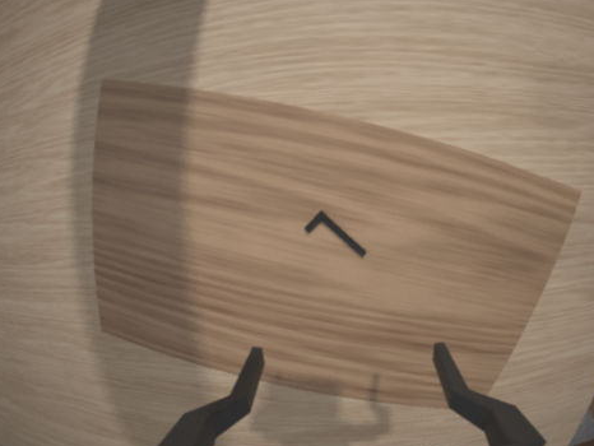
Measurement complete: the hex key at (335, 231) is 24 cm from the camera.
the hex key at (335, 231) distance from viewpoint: 24 cm
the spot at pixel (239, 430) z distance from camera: 32.5 cm
